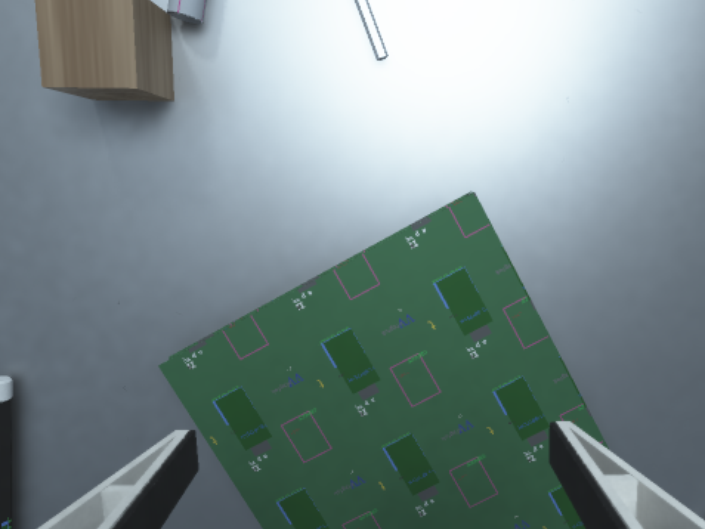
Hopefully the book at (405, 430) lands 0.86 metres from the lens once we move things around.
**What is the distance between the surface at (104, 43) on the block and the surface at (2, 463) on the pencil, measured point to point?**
about 0.2 metres

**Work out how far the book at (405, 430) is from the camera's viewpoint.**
about 0.245 metres

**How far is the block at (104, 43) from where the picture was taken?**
about 0.203 metres

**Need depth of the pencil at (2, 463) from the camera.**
about 0.266 metres

